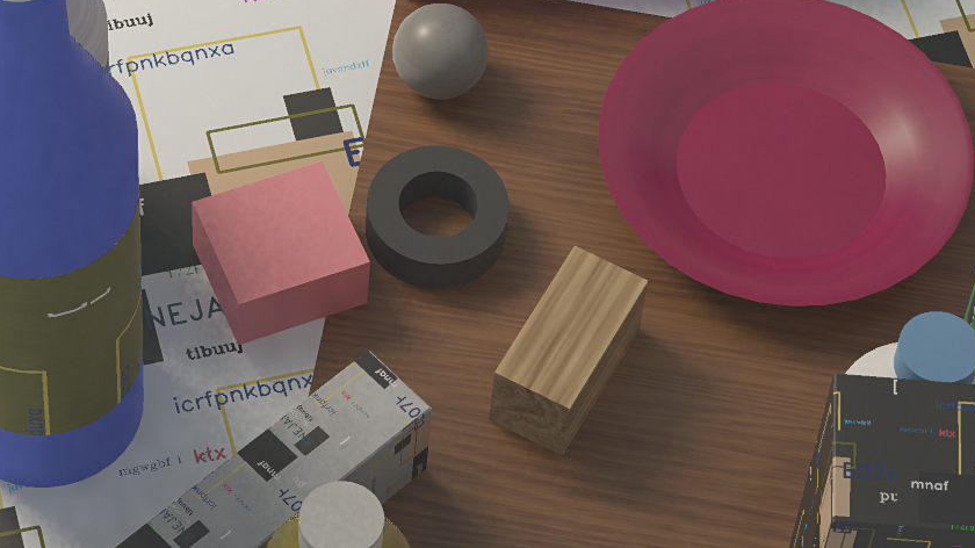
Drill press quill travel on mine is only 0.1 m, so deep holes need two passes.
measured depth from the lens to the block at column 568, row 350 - 1.5 m
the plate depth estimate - 1.6 m
